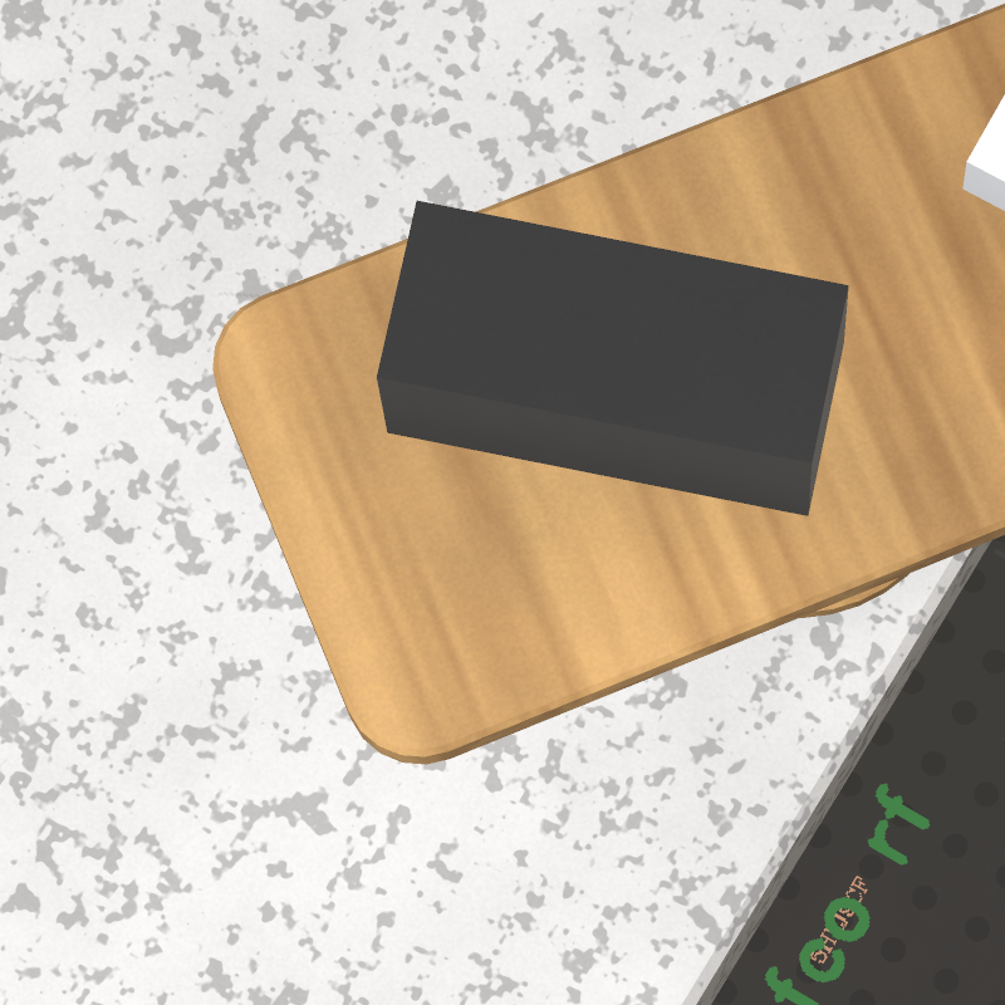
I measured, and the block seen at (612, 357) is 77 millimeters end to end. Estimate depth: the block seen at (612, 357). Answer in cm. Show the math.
Real span = 7.7 cm (your figure)
Opposite edges: (391, 314), (830, 401)
Span in pixels = sqrt((830 - 391)^2 + (401 - 314)^2) = 448 px
Focal length: about 6040 px
Depth = focal length * real span / span in pixels = 6040 * 7.7 / 448 = 103.8 cm
